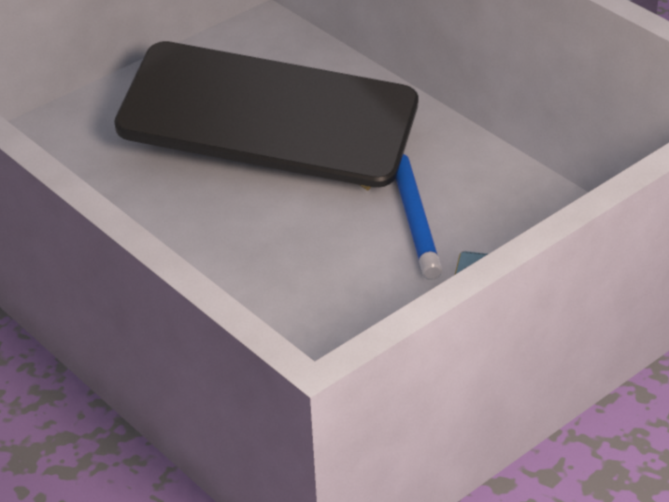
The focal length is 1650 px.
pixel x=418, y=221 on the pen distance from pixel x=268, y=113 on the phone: 5 inches
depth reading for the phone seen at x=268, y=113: 36 inches
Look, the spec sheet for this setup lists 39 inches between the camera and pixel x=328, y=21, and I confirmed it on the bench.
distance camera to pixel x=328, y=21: 39 inches
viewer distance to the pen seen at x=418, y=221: 33 inches
